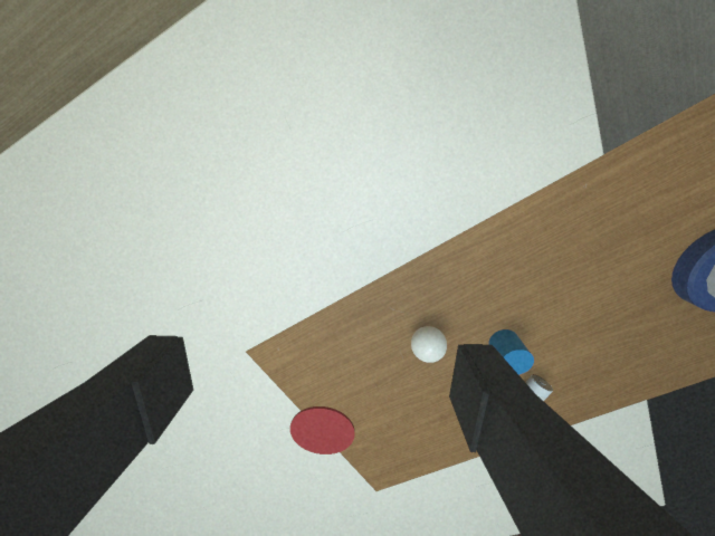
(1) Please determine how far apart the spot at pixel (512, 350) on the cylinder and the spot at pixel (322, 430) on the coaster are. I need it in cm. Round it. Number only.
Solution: 28
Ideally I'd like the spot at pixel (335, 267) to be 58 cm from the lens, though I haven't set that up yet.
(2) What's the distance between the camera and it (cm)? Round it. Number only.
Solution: 32
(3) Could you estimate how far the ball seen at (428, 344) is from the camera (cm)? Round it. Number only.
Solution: 32
